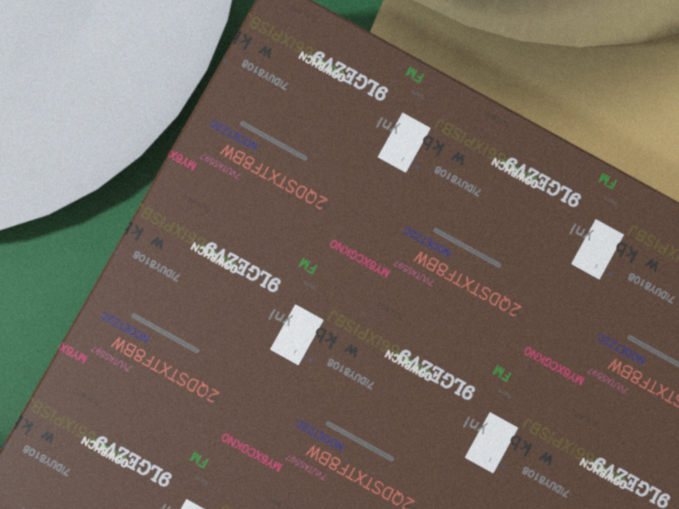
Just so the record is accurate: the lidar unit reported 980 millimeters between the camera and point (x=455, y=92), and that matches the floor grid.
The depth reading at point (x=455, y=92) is 980 millimeters.
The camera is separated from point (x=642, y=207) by 977 millimeters.
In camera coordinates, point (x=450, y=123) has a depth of 979 millimeters.
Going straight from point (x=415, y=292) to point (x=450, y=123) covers 61 millimeters.
